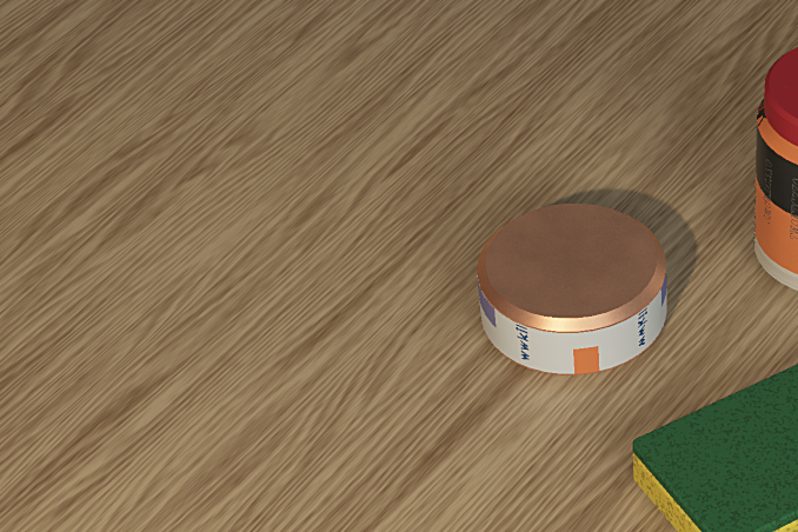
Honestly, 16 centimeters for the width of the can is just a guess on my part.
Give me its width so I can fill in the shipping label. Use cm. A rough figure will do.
8 centimeters
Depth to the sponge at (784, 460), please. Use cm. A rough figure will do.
96 centimeters
